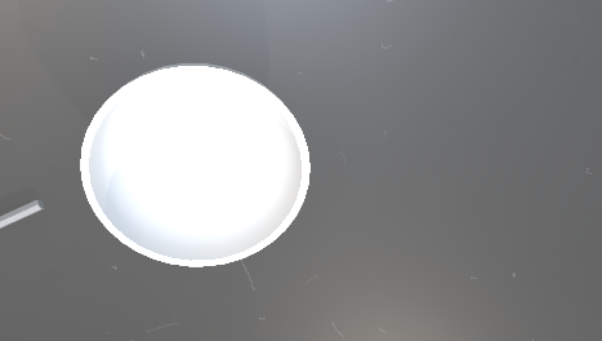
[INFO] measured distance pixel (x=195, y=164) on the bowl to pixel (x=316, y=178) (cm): 5.3
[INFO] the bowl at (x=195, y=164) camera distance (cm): 27.6
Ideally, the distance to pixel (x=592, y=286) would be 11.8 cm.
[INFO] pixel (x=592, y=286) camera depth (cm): 33.7
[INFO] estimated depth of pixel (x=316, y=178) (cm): 29.1
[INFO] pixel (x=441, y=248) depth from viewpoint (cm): 31.6
